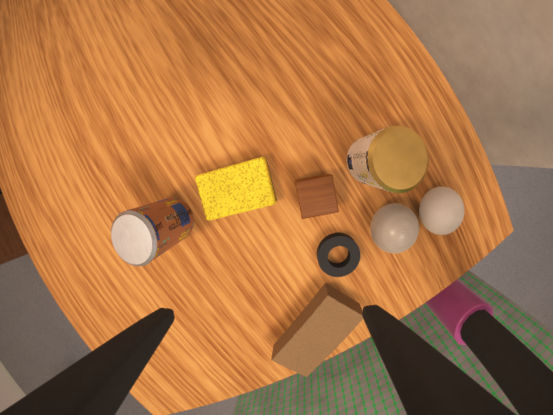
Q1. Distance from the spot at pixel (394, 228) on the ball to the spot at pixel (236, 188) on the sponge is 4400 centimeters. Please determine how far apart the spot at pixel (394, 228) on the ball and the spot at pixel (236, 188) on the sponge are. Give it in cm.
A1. About 20.5 centimeters, going by the photo. Is 4400 centimeters a typo?

